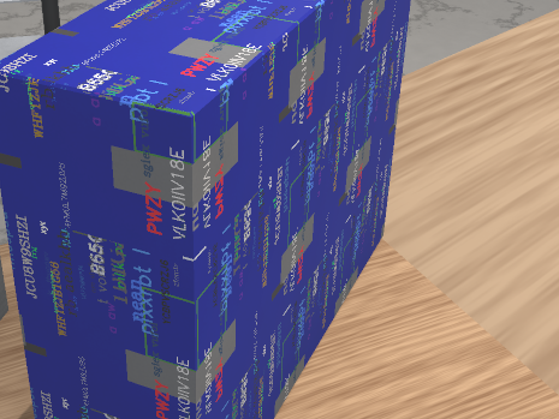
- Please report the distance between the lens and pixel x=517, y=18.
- 302.6 centimeters
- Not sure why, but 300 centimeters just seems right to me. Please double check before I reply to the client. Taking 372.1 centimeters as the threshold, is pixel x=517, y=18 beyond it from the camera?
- no
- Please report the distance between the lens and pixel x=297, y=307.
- 34.6 centimeters
